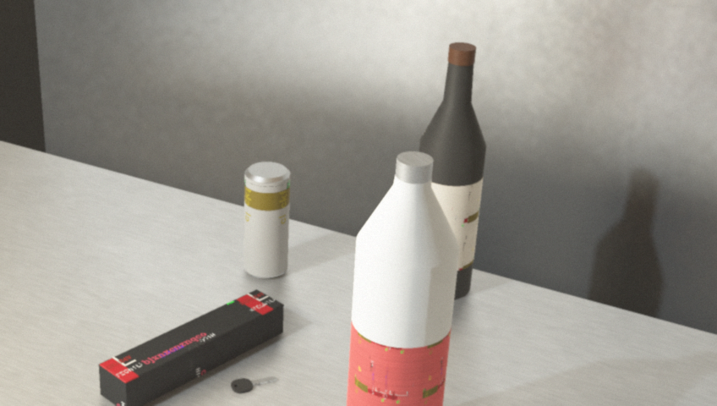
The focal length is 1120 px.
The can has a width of 0.05 meters.
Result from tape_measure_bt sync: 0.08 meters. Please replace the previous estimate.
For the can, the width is 0.08 meters.
